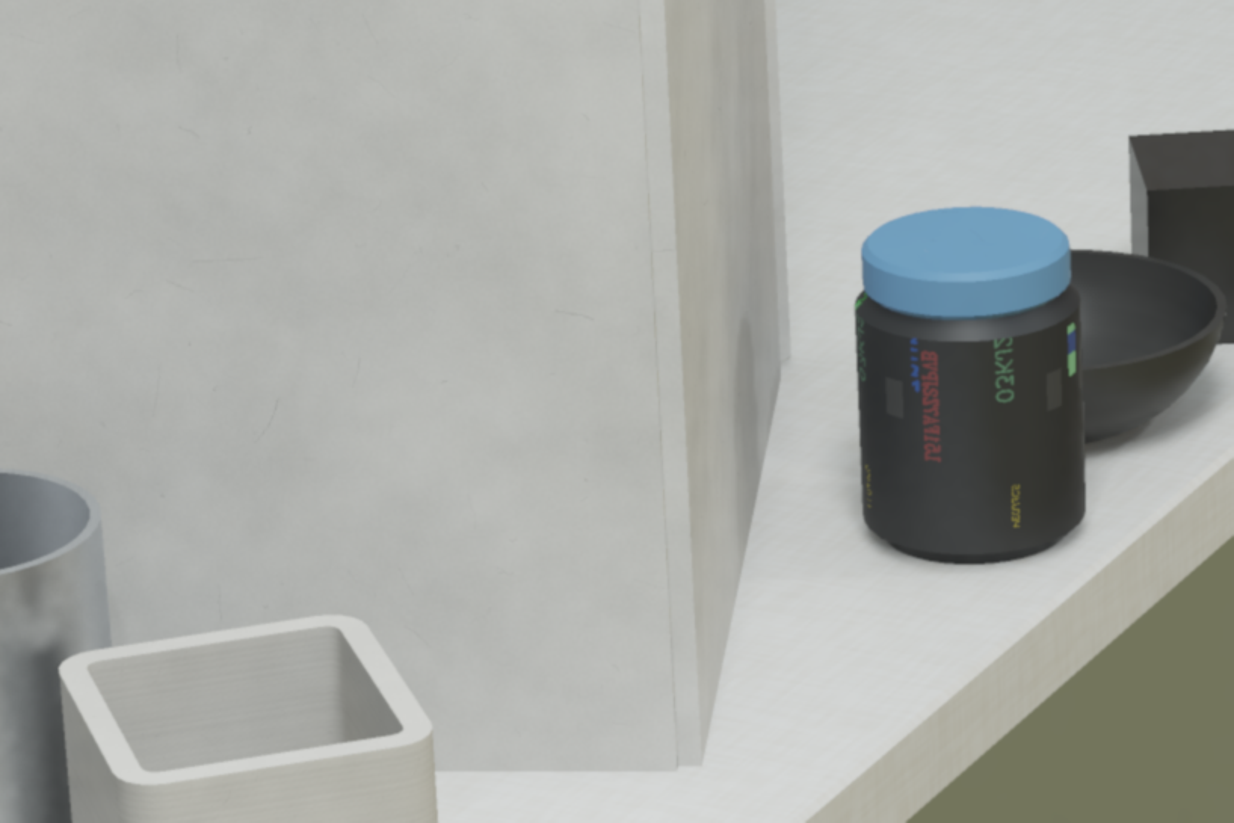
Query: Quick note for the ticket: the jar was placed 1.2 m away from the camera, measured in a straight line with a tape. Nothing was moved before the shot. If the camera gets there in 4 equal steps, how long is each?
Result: 0.3 m
